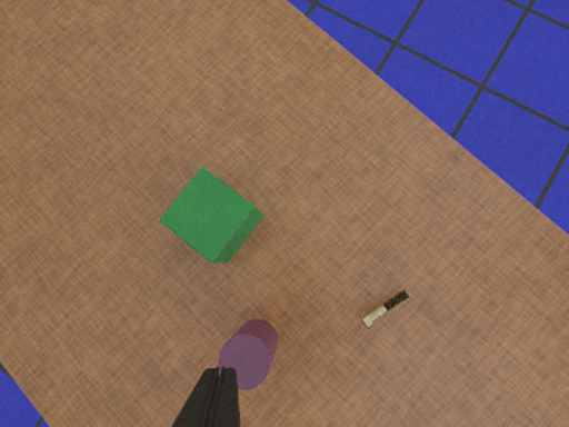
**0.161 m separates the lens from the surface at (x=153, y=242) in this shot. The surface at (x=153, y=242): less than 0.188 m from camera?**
Yep.

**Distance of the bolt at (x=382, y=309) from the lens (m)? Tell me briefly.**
That's 0.144 m.

